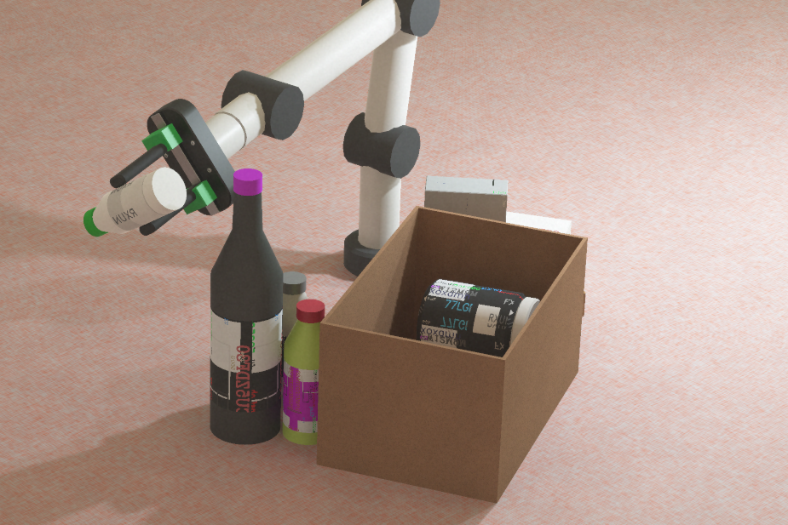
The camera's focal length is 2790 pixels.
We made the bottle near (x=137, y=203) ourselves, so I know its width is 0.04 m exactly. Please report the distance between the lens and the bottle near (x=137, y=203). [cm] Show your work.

Physical span ≈ 4.0 cm, as given
Edge pixels: (125, 185), (143, 225)
Span in the image = √((143 − 125)² + (225 − 185)²) = 44 px
Depth = focal length × physical span ÷ span in the image = 2790 × 4.0 ÷ 44 = 253.6 cm
